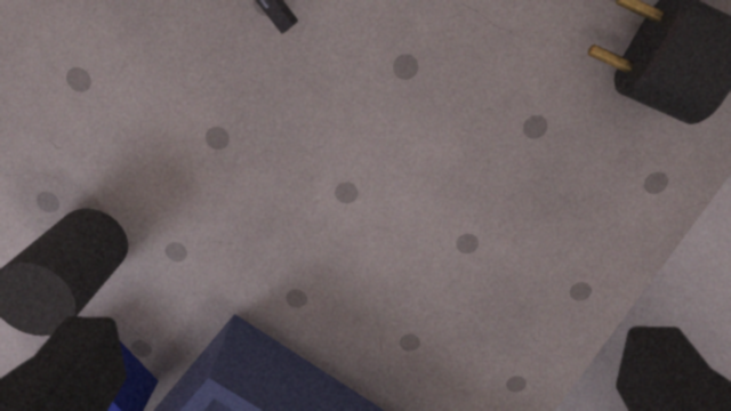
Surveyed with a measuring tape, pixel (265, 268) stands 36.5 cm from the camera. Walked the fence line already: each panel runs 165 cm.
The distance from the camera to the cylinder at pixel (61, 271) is 29.4 cm.
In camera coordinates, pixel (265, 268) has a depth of 36.5 cm.
